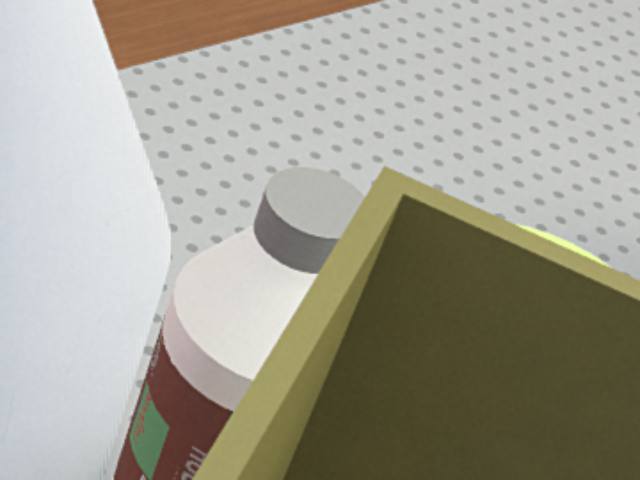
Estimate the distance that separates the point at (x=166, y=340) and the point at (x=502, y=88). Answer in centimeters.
36 centimetres
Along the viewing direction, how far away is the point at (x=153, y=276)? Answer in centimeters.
28.8 centimetres
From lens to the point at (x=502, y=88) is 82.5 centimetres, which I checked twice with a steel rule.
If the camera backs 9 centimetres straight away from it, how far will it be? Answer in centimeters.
91.5 centimetres
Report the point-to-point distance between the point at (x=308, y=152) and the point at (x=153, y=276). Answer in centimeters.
45.8 centimetres
